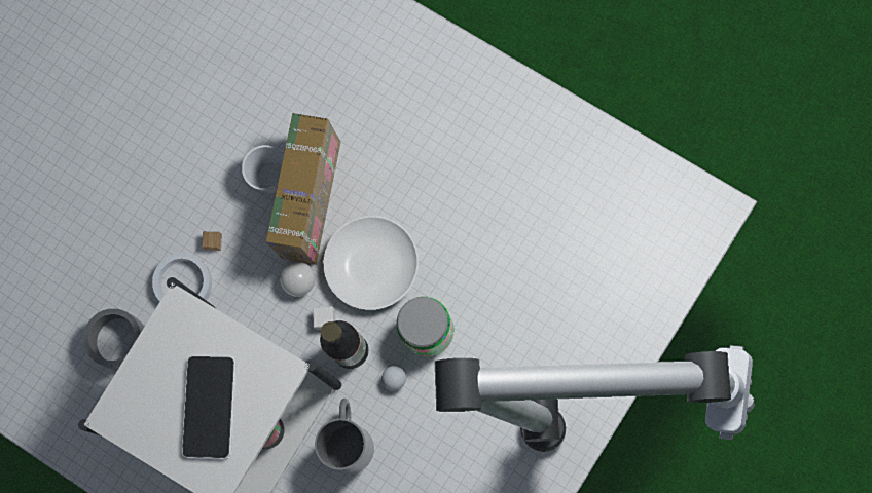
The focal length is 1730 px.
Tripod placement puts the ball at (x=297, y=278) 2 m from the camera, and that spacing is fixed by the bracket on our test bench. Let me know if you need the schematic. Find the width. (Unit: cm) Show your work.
Depth = 200.0 cm (as stated)
Opposite edges: (281, 279), (314, 279)
Size in the image = 314 - 281 = 33 px
Real size = depth * size in the image / focal length = 200.0 * 33 / 1730 = 3.8 cm
